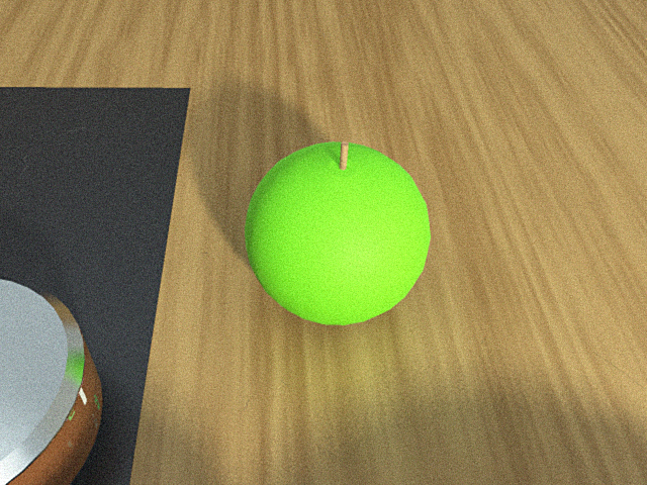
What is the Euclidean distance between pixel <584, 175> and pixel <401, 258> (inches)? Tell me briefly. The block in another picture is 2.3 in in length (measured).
About 6.1 in.
